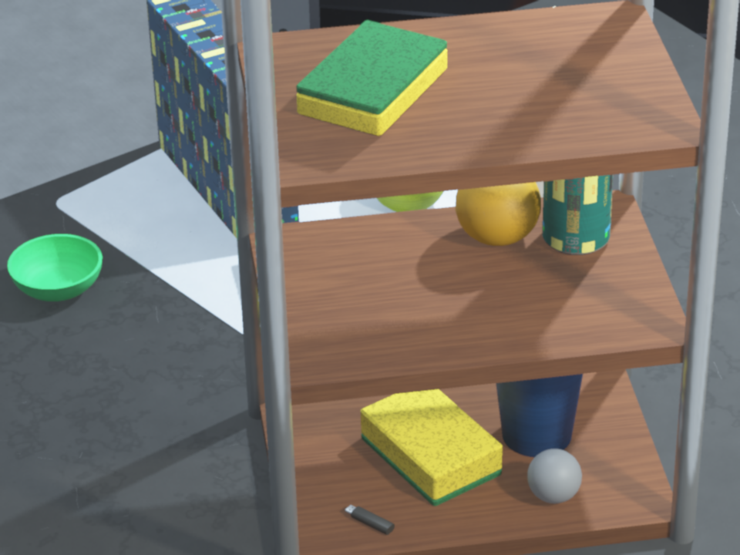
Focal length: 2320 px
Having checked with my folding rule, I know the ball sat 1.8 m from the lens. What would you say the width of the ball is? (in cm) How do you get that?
Distance = 180.0 cm (from the question)
Edge pixels: (527, 475), (581, 475)
Apparent size = 581 - 527 = 54 px
True size = distance × apparent size / focal length = 180.0 × 54 / 2320 = 4.2 cm
